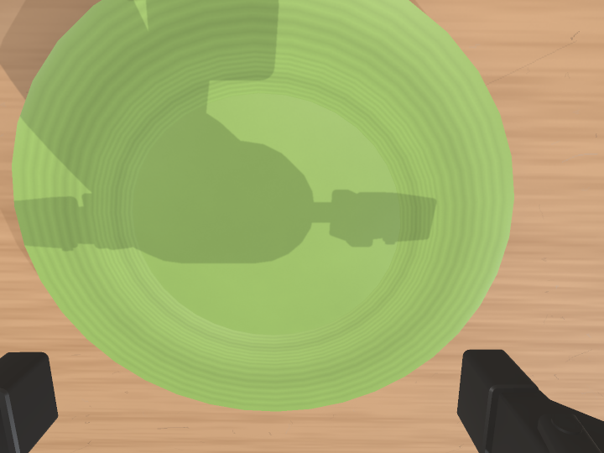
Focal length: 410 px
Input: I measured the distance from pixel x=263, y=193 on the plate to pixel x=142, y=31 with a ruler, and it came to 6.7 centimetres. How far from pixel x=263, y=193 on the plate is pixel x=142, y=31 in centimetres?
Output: 6.7 centimetres
